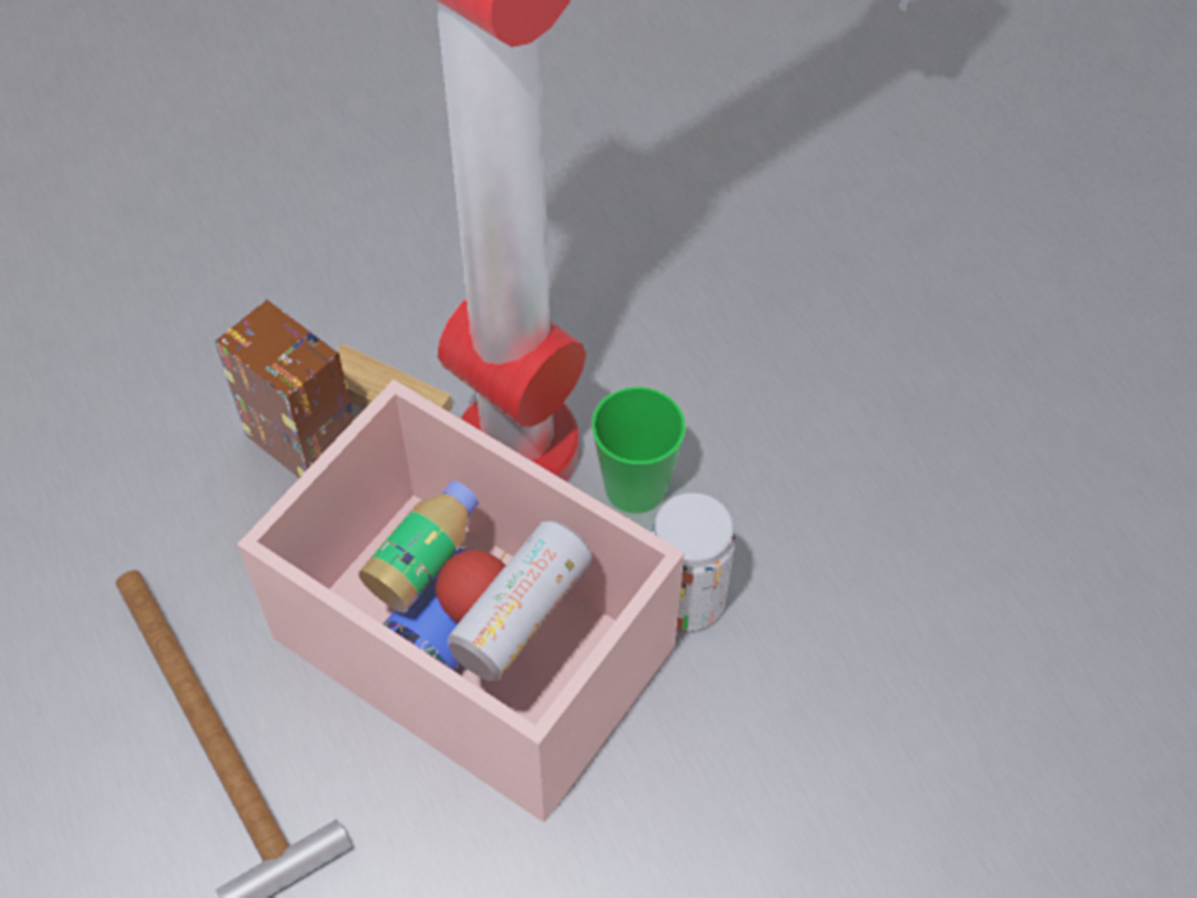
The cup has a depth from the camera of 147 centimetres.
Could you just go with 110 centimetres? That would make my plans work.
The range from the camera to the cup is 147 centimetres.
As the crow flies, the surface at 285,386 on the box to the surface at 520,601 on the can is 30 centimetres.
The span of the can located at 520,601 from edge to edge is 5 centimetres.
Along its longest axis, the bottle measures 12 centimetres.
